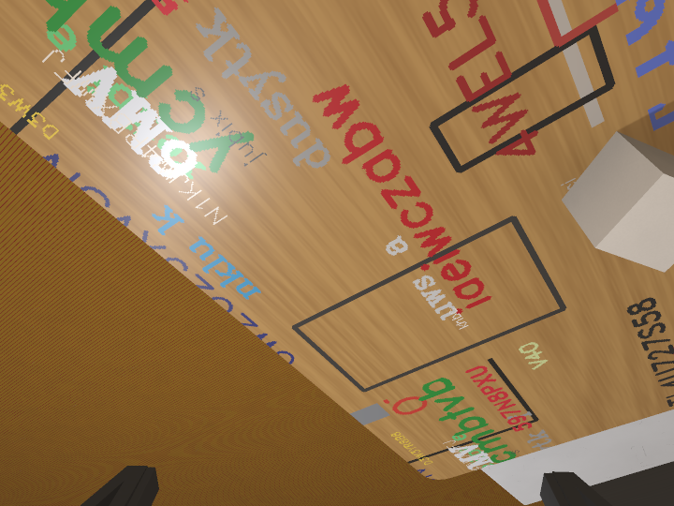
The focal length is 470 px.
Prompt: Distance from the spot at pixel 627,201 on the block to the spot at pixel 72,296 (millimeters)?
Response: 1672 millimetres

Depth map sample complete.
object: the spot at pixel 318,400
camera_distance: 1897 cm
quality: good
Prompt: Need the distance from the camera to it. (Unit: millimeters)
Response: I think there's been a mix-up: it looks like 1897 millimetres, not 1897 cm.

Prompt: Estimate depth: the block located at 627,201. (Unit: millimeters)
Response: 192 millimetres

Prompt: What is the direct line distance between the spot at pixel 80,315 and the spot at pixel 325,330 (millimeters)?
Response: 1568 millimetres

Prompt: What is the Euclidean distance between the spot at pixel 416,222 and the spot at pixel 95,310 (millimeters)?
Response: 1598 millimetres

